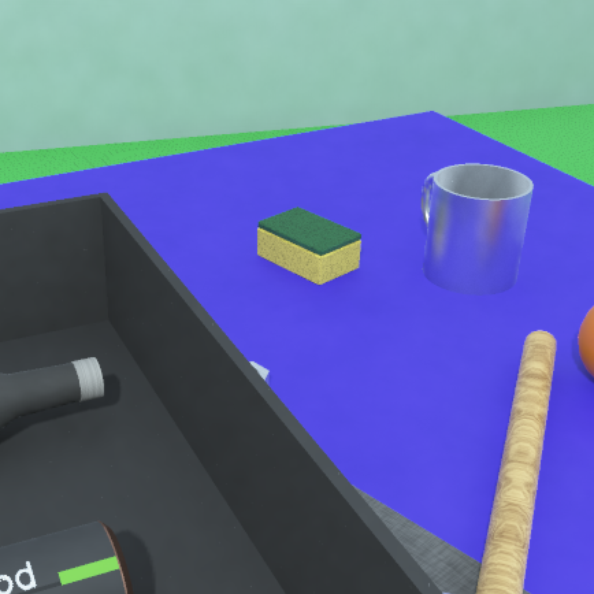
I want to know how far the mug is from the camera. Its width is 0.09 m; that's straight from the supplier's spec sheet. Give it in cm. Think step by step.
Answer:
Real size = 9.0 cm (from the question)
Edges: (423, 219), (523, 237)
Size in pixels = sqrt((523 - 423)**2 + (237 - 219)**2) = 102 px
Focal length ~ 970 px
Depth = focal length * real size / size in pixels = 970 * 9.0 / 102 = 85.6 cm
